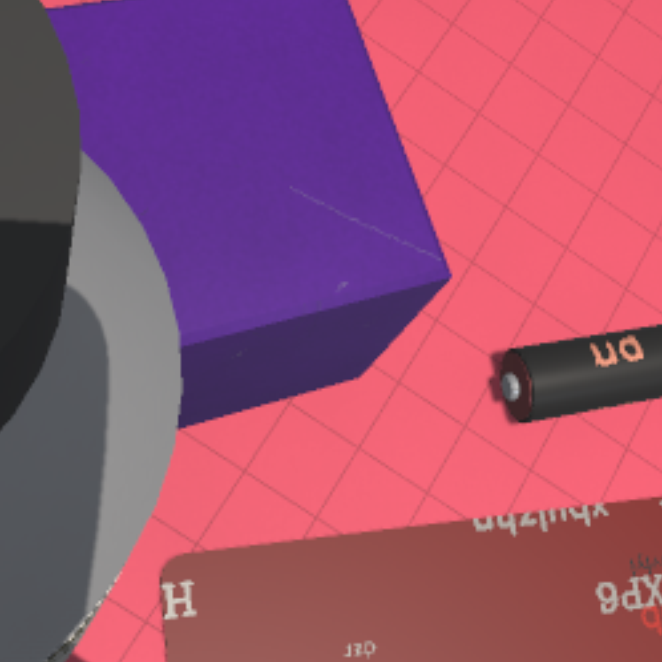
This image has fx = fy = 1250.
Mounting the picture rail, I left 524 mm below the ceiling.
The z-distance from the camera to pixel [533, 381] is 166 mm.
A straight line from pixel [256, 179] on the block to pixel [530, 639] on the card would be 74 mm long.
